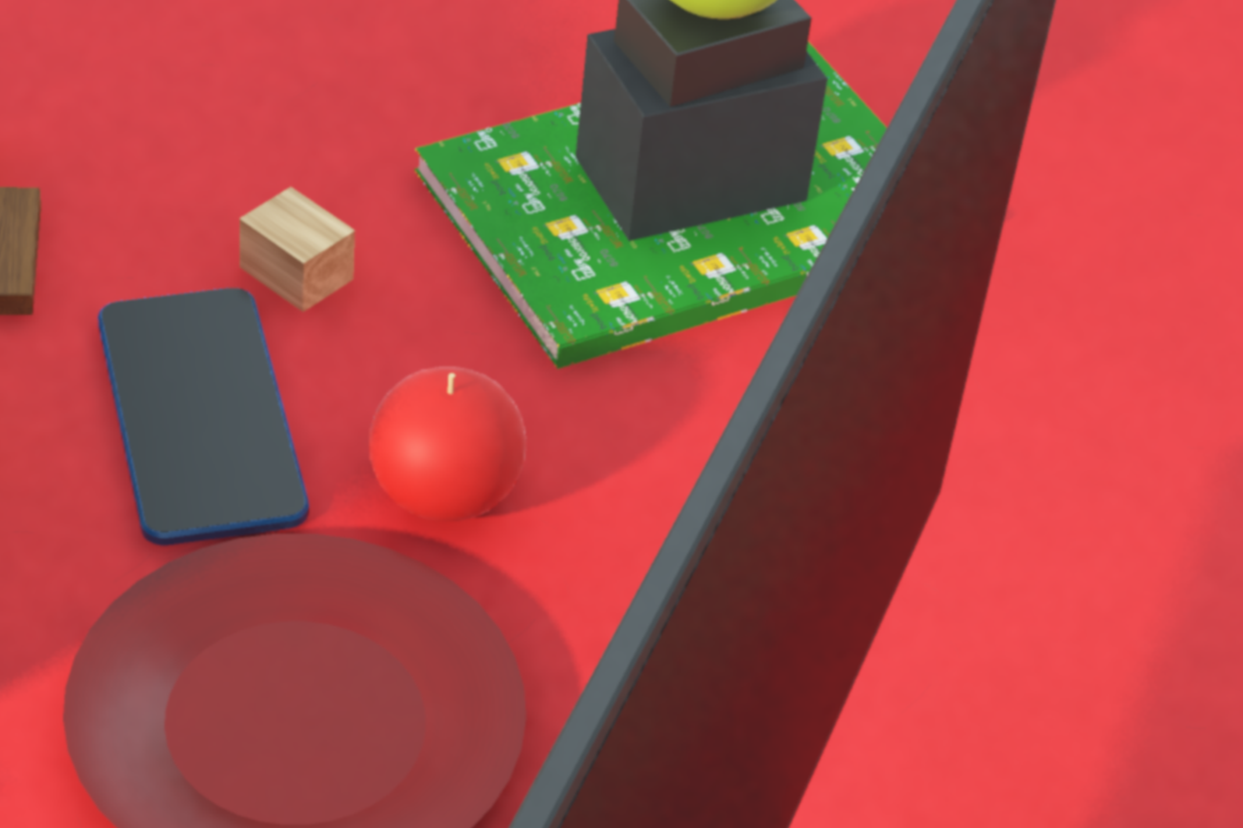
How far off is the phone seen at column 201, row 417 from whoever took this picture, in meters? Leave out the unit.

1.3

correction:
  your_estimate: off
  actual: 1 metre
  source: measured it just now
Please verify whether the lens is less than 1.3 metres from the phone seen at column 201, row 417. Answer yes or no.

Yes

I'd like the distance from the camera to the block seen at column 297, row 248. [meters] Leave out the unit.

1

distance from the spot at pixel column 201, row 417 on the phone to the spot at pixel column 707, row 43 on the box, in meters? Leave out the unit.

0.2

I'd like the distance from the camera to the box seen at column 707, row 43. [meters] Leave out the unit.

1

